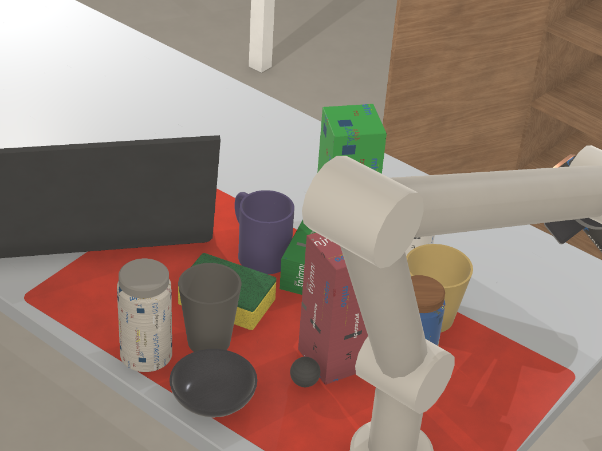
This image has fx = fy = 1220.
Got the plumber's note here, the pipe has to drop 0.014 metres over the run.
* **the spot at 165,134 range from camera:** 1.93 metres
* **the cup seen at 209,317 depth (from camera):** 1.49 metres
